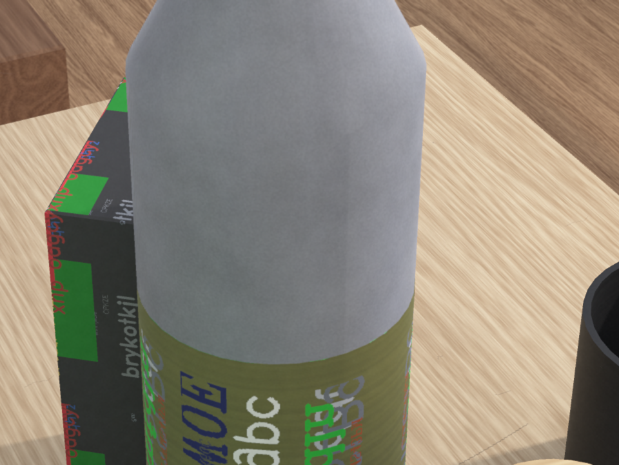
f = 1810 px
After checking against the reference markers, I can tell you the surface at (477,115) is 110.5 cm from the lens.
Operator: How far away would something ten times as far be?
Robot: Going by the figure you gave, it's 1105 cm.
